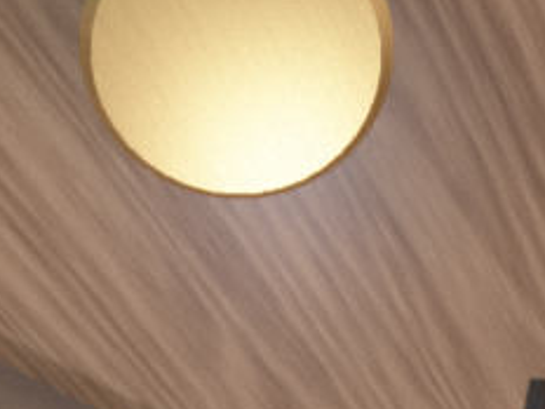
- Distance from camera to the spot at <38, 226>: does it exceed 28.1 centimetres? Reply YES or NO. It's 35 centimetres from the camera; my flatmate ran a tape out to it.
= YES
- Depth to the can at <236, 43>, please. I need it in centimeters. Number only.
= 26.2
